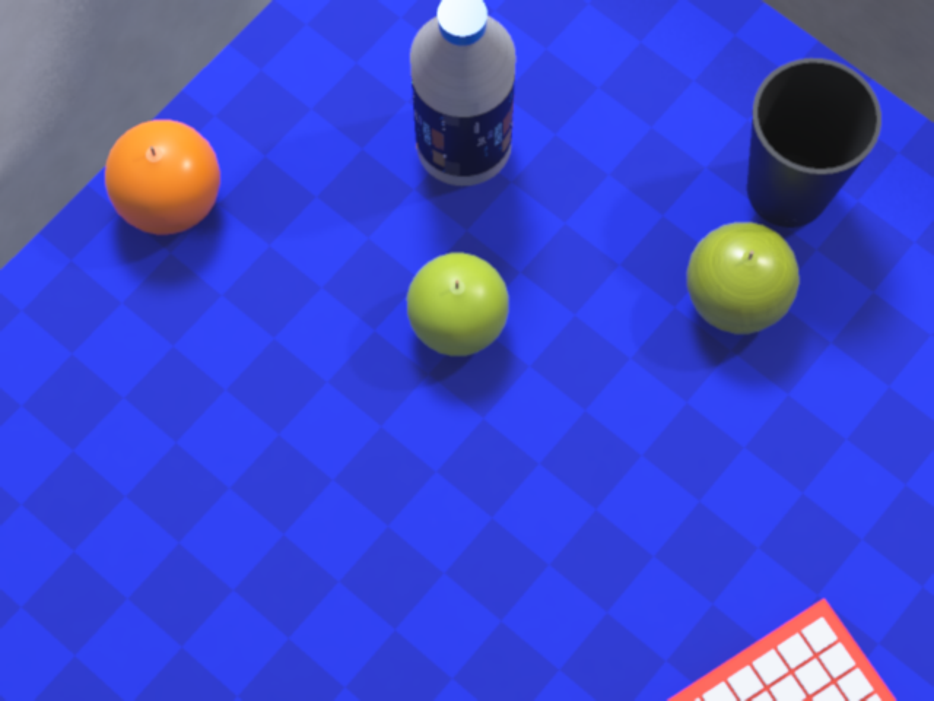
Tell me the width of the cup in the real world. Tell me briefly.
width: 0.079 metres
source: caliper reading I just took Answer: 0.079 metres
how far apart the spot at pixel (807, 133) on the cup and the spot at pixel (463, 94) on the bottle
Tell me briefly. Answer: Straight line: 0.256 metres.
